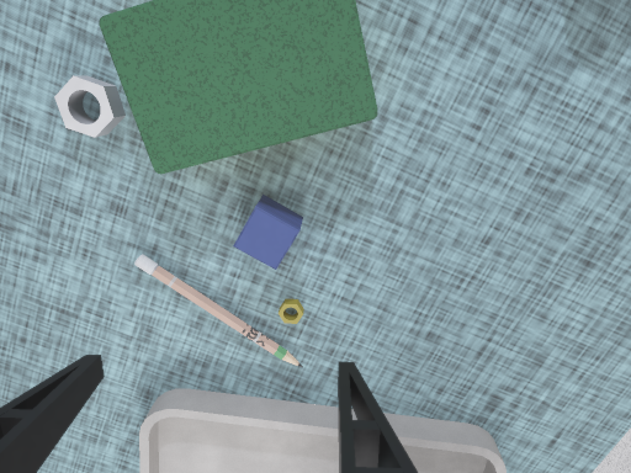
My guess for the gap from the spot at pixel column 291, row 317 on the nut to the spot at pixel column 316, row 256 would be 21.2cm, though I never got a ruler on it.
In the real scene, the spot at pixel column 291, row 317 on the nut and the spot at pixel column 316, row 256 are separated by 4cm, point to point.
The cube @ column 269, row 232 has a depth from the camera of 22.3cm.
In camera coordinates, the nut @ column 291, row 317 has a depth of 26.3cm.
